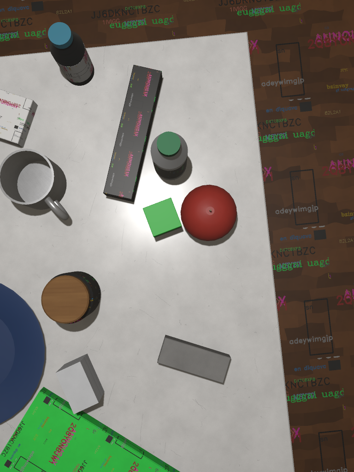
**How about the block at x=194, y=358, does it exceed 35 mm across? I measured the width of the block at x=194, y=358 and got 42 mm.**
Yes.

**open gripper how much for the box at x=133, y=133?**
46 mm.

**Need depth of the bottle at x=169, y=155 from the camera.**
651 mm.

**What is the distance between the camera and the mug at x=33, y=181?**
792 mm.

